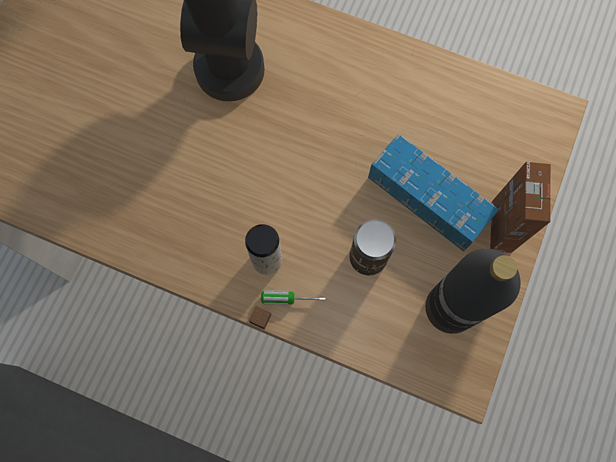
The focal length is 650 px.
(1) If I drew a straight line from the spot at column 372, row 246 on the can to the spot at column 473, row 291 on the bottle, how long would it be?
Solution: 7.9 inches
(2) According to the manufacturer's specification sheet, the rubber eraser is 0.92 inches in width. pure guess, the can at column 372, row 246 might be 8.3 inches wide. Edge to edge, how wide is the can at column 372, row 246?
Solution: 2.4 inches
